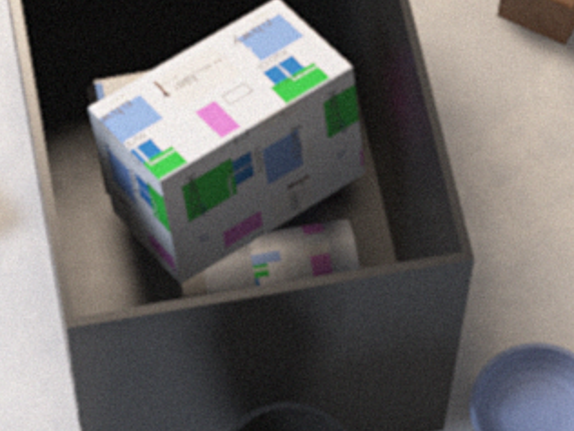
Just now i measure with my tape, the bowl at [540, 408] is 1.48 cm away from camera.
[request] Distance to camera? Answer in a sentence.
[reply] Roughly 1.48 m. The 1.48 cm figure must have the wrong number or unit.
